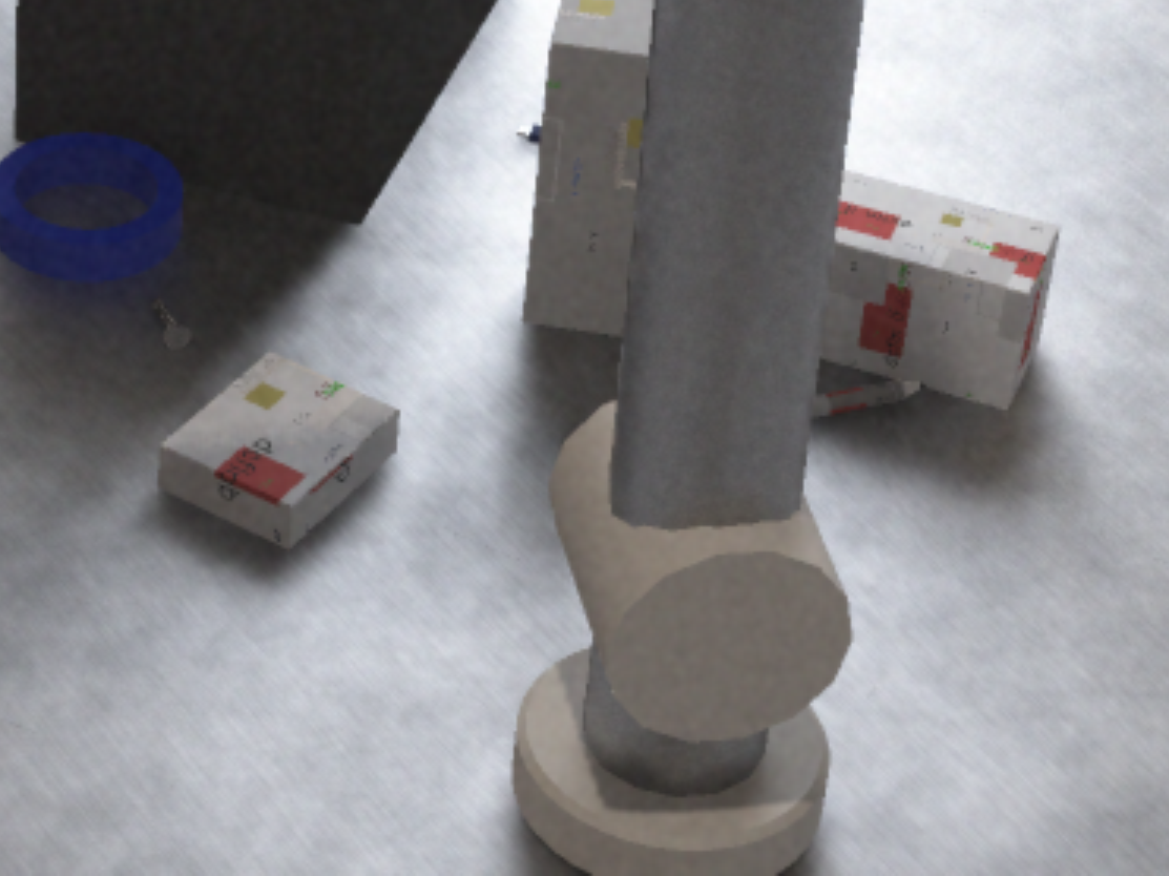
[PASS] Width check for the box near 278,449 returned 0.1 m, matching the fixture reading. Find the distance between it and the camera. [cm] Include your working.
Actual size ≈ 10.0 cm (from the question)
Edge pixels: (199, 411), (358, 486)
Size in the image = sqrt((358 - 199)^2 + (486 - 411)^2) = 176 px
Focal length ≈ 4230 px
Distance = focal length * actual size / size in the image = 4230 * 10.0 / 176 = 240.3 cm
